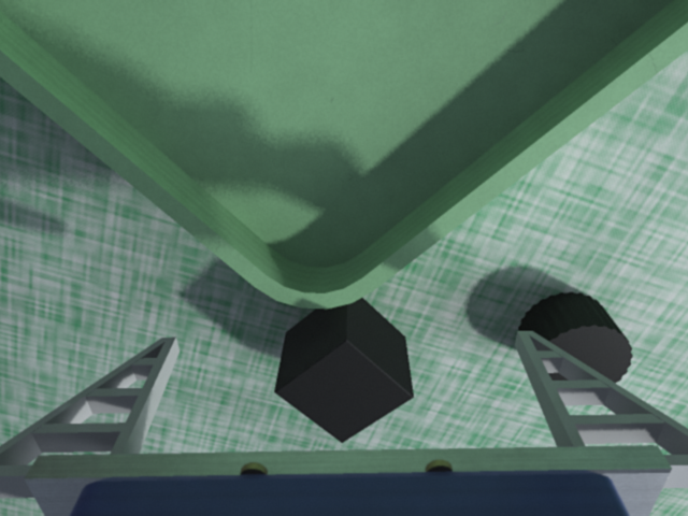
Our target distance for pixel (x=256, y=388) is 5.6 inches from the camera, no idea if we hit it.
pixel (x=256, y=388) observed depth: 7.6 inches.
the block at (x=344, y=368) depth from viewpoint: 5.8 inches.
